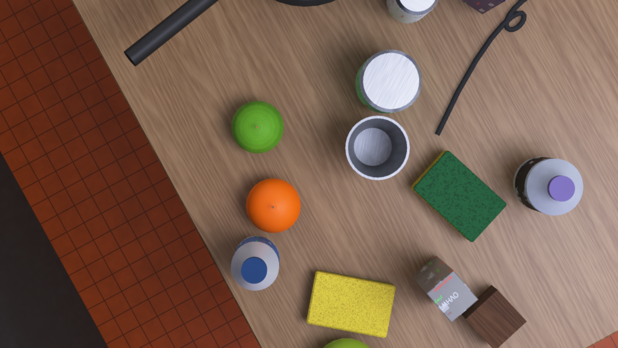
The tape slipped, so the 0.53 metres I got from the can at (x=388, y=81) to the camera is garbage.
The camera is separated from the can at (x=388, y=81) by 1.64 metres.
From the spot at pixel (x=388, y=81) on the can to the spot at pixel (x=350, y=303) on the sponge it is 0.29 metres.
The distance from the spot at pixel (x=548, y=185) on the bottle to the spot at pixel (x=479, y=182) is 0.12 metres.
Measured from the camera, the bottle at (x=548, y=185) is 1.62 metres away.
